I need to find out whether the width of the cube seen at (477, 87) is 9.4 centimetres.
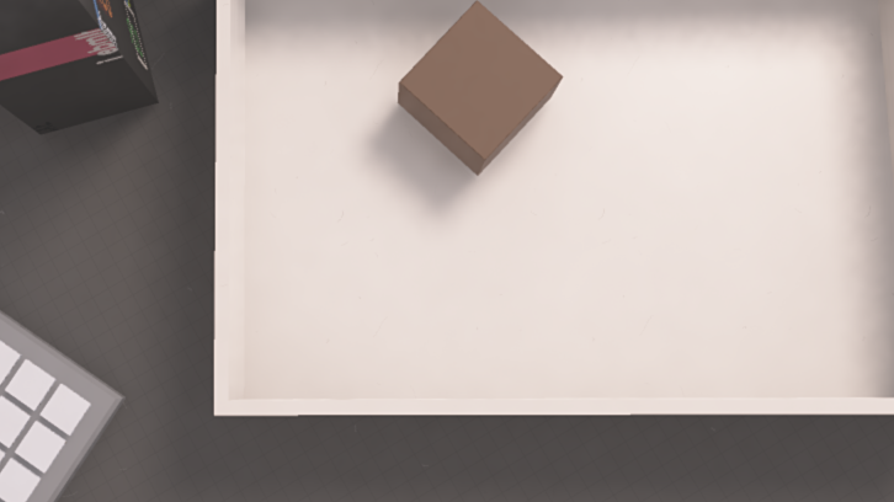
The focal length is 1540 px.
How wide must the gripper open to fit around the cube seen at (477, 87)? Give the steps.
Distance ≈ 65.3 cm
Opposite edges: (433, 46), (521, 127)
Size in pixels = √((521 − 433)² + (127 − 46)²) = 120 px
Real size = distance × size in pixels / focal length = 65.3 × 120 / 1540 = 5.1 cm
